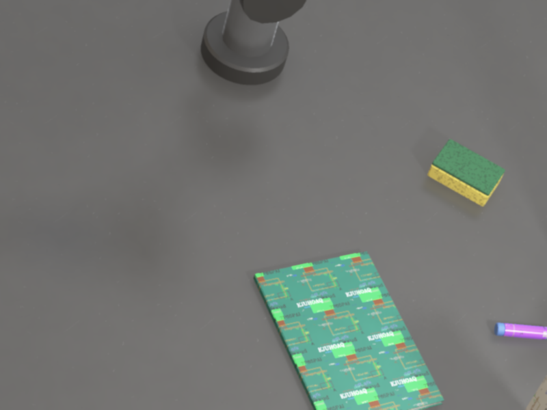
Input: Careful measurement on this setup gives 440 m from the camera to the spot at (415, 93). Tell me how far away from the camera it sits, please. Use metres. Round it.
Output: It looks closer to 2.3 m, so I'd double-check that 440 m.
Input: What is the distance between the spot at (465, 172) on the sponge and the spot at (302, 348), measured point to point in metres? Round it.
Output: ~0.4 m.
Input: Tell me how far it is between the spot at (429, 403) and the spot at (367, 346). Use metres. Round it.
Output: ~0.1 m.
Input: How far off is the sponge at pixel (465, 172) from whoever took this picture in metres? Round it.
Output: ~2.2 m.
